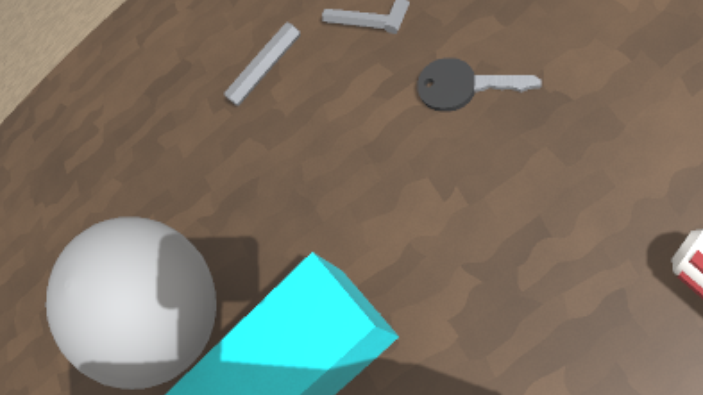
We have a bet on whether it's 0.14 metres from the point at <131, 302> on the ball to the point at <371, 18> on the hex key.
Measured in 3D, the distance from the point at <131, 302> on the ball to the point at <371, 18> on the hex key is 0.156 metres.
